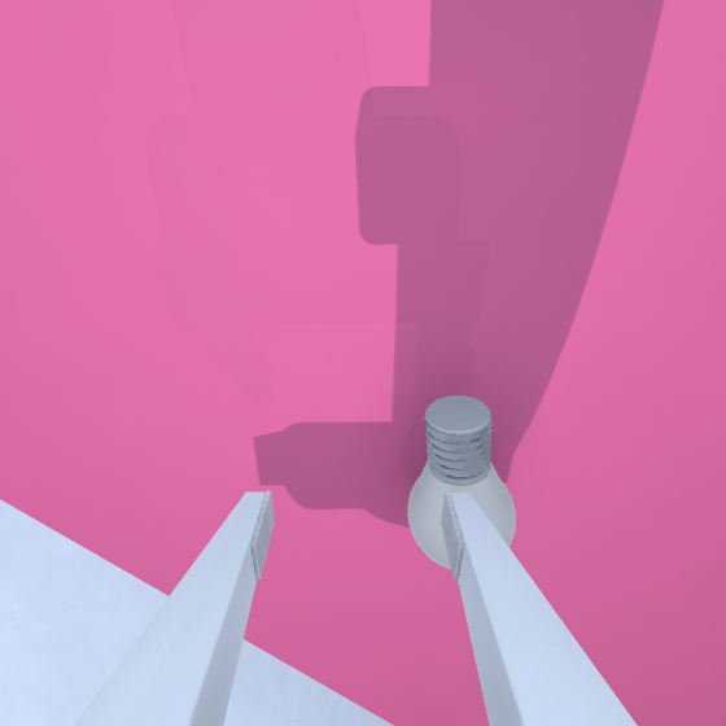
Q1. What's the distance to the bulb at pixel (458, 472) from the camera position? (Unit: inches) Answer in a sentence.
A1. It's roughly 6.2in from the lens.

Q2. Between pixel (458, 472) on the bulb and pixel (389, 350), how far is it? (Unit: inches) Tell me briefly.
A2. About 2.2in, straight-line.

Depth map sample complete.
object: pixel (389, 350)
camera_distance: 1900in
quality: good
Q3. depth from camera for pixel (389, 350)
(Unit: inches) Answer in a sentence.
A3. Roughly 6.7in. The 1900in figure must have the wrong number or unit.

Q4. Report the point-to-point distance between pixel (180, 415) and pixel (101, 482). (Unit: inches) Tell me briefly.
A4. roughly 2.4in

